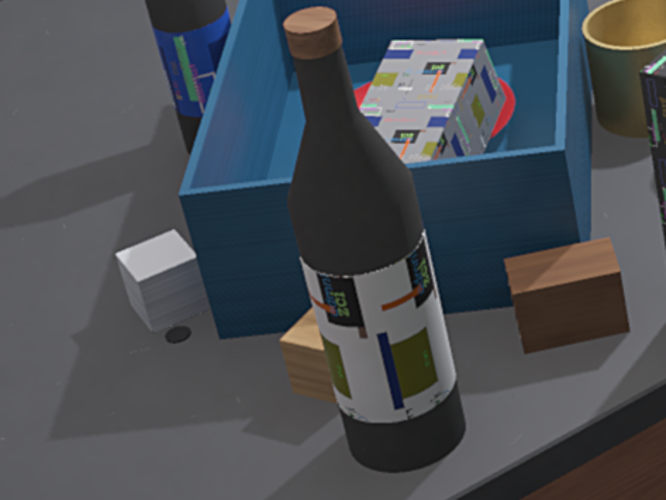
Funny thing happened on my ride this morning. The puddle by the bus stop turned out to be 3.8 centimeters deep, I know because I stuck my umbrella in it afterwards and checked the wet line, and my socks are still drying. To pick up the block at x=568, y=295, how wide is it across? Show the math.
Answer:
Depth ~ 141.8 cm
Opposite edges: (514, 306), (622, 283)
Span in pixels = sqrt((622 - 514)**2 + (306 - 283)**2) = 110 px
Focal length ~ 2170 px
Real span = depth * span in pixels / focal length = 141.8 * 110 / 2170 = 7.2 cm
